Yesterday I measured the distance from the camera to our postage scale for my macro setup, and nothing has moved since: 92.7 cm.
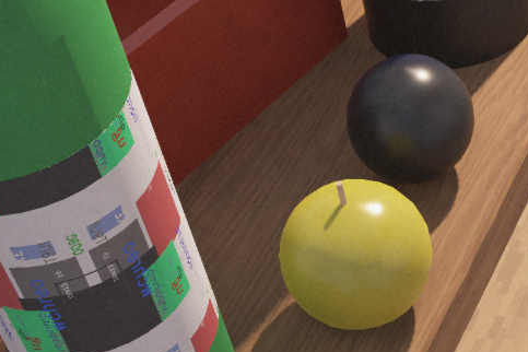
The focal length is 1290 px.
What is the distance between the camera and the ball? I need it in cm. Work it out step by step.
Real size ≈ 5.5 cm
Edge pixels: (347, 119), (473, 119)
Size in the image = 473 - 347 = 126 px
Depth = focal length * real size / size in the image = 1290 * 5.5 / 126 = 56.3 cm
